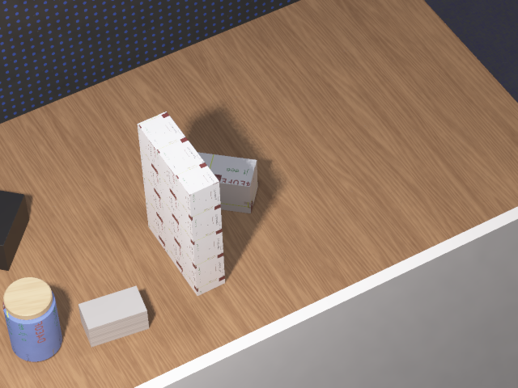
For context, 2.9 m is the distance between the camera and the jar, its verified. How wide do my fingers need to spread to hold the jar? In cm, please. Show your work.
Depth ≈ 290.0 cm (your figure)
Opposite edges: (7, 324), (57, 314)
Apparent size = √((57 − 7)² + (324 − 314)²) = 51 px
Focal length ≈ 1760 px
True size = depth × apparent size / focal length = 290.0 × 51 / 1760 = 8.4 cm
